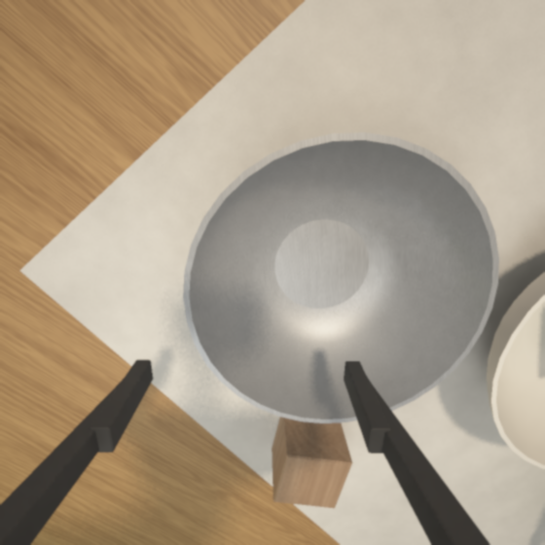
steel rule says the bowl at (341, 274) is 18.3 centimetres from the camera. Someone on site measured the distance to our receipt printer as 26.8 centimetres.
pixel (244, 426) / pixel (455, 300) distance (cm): 16.2
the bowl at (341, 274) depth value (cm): 18.3
